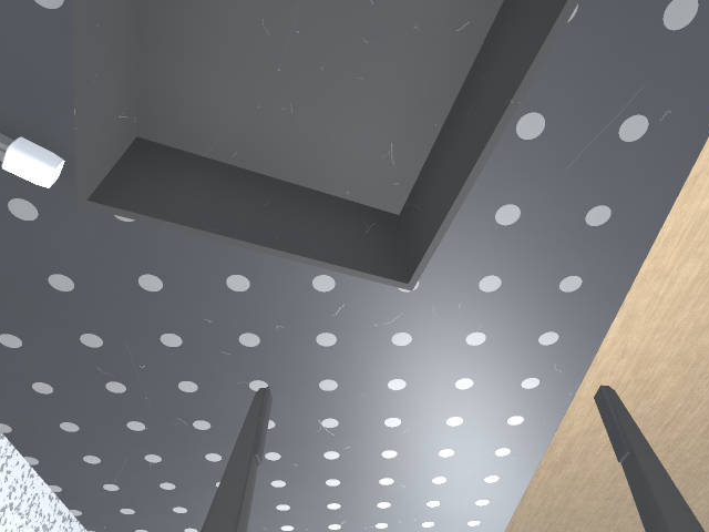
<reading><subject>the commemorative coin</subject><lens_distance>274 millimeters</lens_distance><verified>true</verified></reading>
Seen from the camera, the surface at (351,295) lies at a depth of 342 millimeters.
